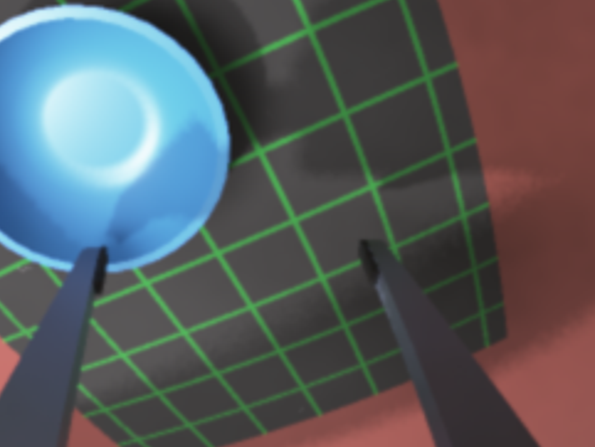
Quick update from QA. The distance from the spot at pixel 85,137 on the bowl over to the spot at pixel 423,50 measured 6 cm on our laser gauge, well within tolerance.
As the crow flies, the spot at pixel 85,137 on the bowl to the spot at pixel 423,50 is 6 cm.
